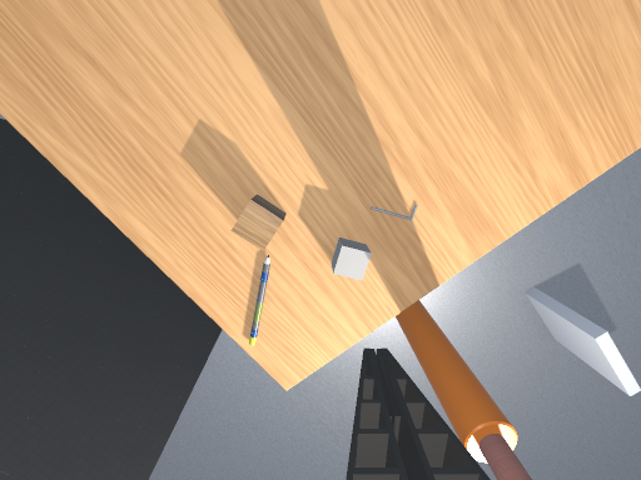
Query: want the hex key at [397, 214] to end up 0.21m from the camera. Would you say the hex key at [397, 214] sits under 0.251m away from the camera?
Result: no
